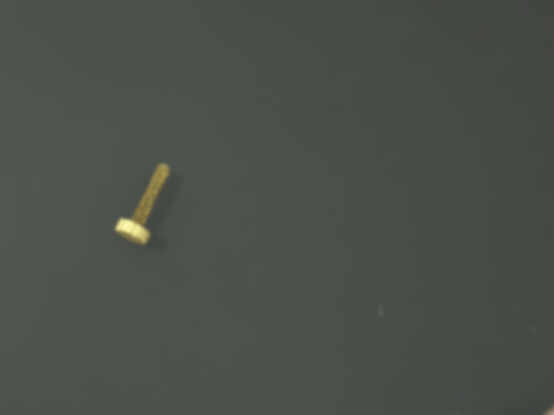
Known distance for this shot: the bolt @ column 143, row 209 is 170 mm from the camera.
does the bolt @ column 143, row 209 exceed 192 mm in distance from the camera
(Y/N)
N
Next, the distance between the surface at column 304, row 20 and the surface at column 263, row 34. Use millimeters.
20 mm
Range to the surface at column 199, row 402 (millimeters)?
173 mm
